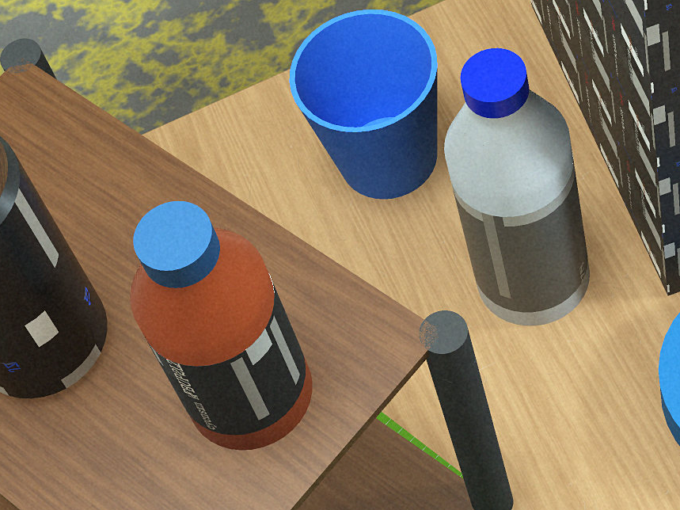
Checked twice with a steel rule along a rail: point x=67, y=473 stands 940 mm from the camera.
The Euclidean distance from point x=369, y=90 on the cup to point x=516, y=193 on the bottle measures 223 mm.
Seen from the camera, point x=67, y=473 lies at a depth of 940 mm.
